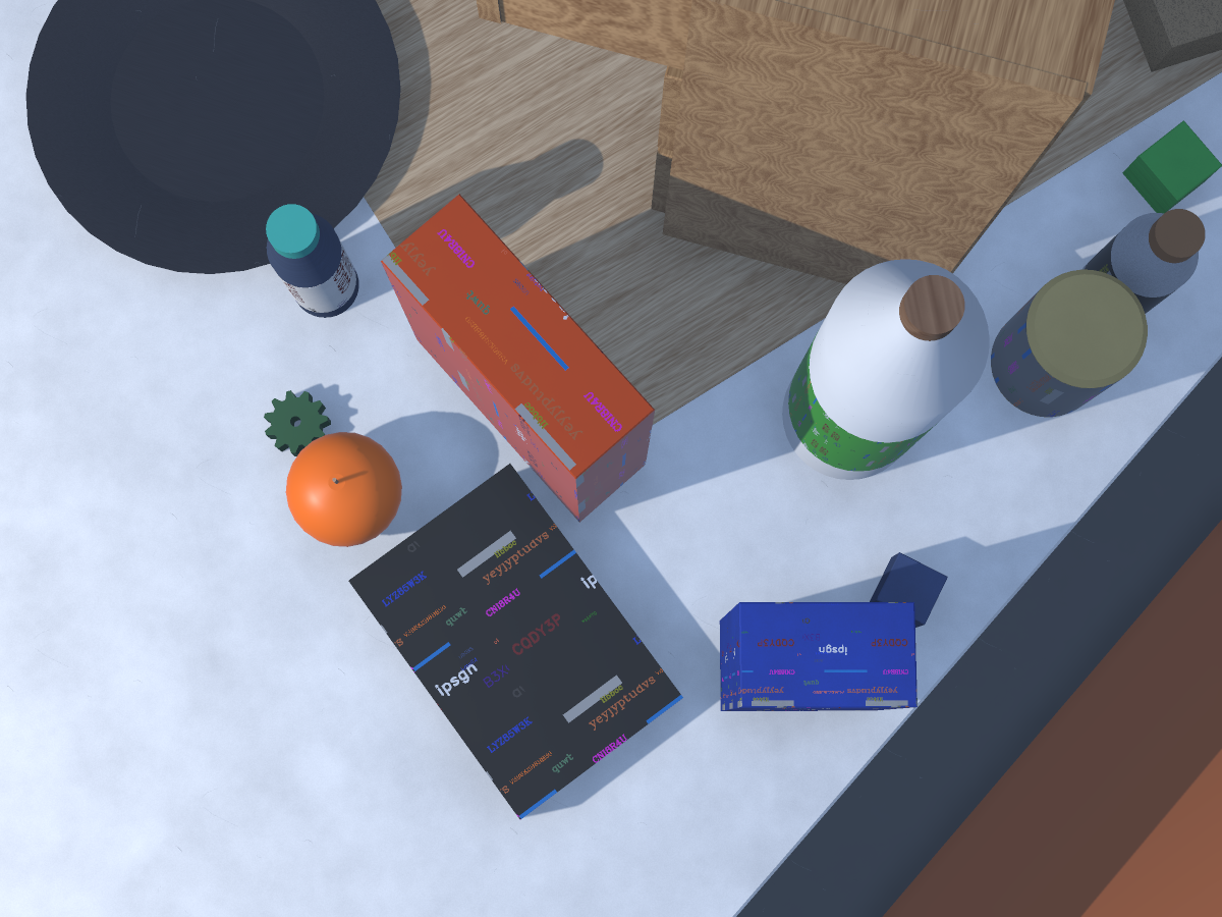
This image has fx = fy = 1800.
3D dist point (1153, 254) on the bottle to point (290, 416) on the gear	55.3 centimetres.
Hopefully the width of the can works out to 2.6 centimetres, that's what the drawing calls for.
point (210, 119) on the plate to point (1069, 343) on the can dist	58.6 centimetres.
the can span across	7.1 centimetres.
